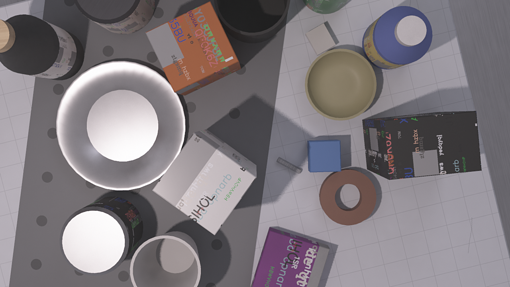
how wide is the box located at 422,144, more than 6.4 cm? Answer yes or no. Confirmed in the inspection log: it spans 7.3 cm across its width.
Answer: yes
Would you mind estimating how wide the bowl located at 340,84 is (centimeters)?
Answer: 9.8 cm
